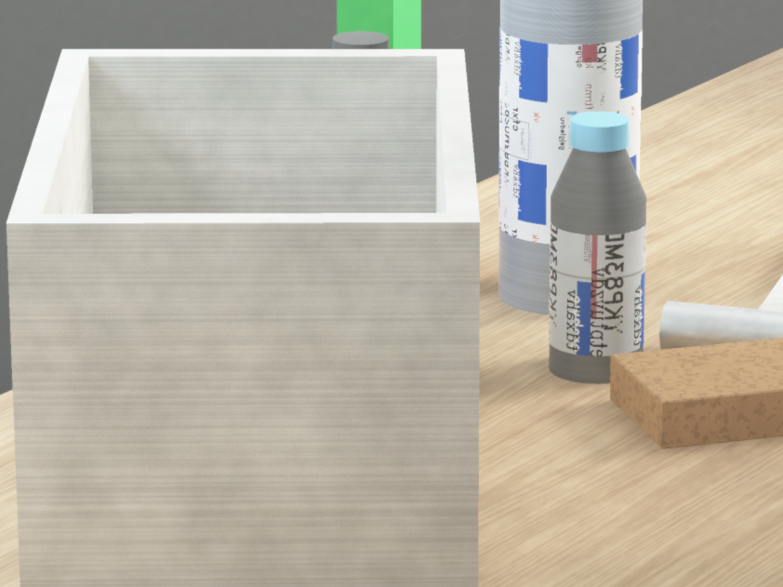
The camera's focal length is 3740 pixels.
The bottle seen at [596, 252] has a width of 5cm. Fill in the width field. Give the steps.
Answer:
Actual span ≈ 5.0 cm (as stated)
Answer: 5.0 cm
